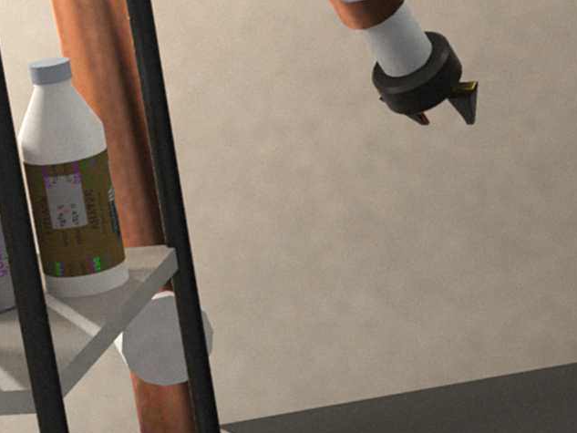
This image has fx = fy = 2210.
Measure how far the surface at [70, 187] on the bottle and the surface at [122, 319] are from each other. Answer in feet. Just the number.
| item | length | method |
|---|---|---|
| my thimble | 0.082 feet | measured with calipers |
0.3
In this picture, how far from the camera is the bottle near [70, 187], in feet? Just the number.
5.2
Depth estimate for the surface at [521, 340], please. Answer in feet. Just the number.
8.1
